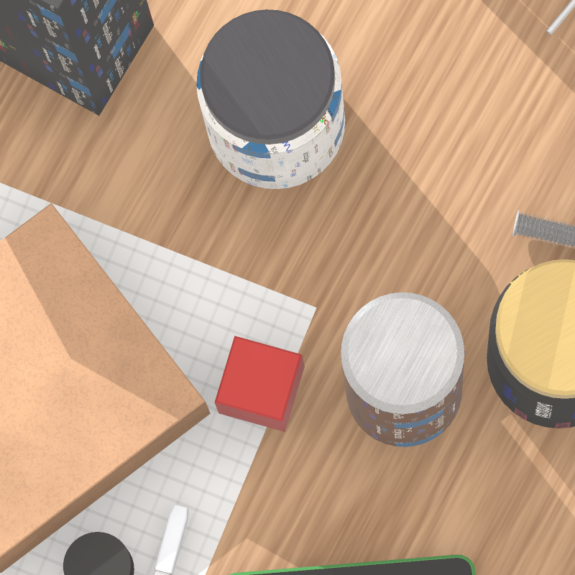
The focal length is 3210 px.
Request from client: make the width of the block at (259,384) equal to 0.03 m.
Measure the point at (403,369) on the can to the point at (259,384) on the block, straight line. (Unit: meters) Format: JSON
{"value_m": 0.12}
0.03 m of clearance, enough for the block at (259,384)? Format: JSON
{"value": false}
